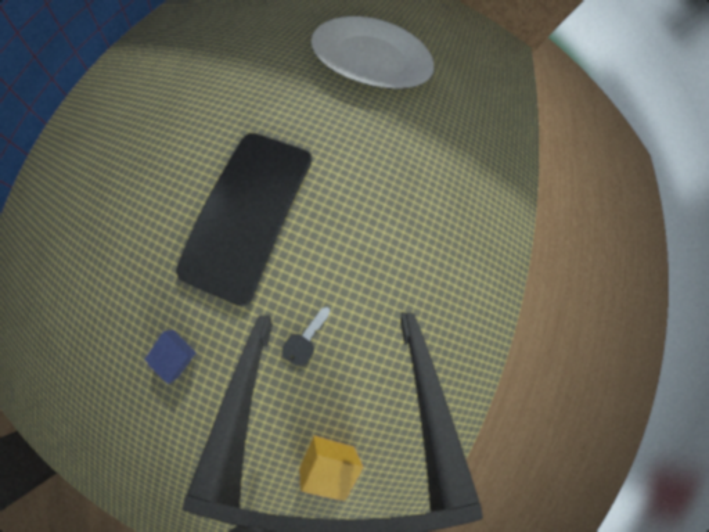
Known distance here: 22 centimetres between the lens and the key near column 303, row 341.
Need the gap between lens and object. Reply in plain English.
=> That's 22 centimetres.
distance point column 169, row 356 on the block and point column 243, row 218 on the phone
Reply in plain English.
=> Straight line: 13.3 centimetres.
